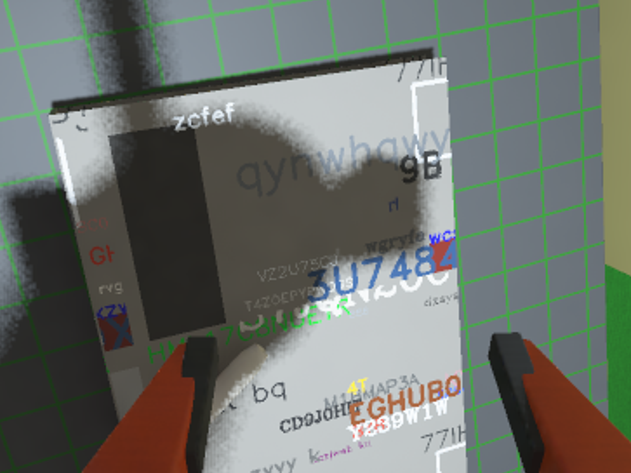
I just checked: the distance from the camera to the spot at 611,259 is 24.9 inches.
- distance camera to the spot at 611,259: 24.9 inches
